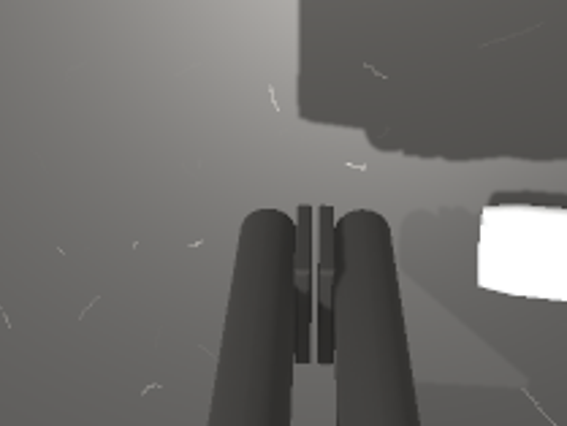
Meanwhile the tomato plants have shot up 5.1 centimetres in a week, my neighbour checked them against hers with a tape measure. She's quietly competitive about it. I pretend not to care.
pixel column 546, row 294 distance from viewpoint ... 16 centimetres
